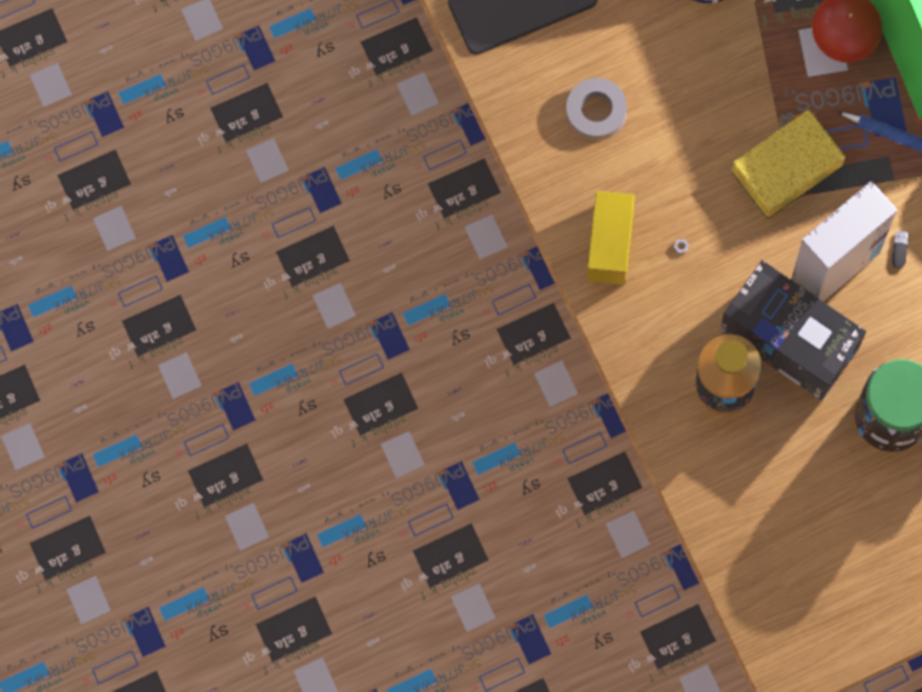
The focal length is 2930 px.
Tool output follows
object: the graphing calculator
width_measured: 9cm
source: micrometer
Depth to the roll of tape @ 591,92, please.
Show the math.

Real span ≈ 5.8 cm
Opposite edges: (567, 109), (625, 109)
Span in pixels = 625 - 567 = 58 px
Depth = focal length · real span / span in pixels = 2930 · 5.8 / 58 = 293.0 cm
